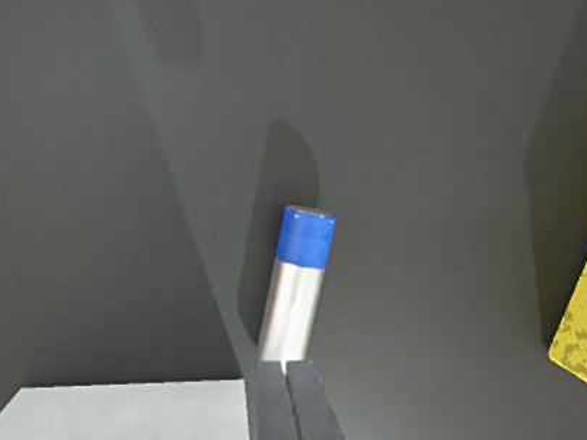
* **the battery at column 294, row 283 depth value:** 4.3 in
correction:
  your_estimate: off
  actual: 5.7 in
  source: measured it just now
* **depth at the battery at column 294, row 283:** 5.7 in
